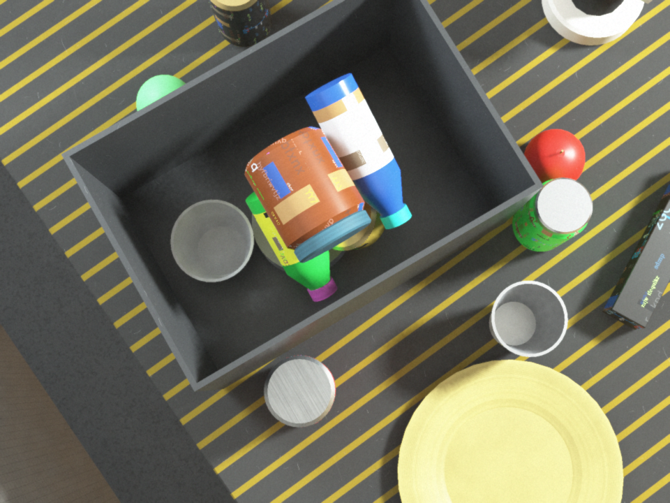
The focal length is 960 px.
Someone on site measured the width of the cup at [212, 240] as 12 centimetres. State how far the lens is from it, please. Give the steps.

Actual size ~ 12.0 cm, as given
Edges: (182, 270), (241, 211)
Apparent size = sqrt((241 - 182)**2 + (270 - 211)**2) = 83 px
Distance from the camera = focal length * actual size / apparent size = 960 * 12.0 / 83 = 138.8 cm
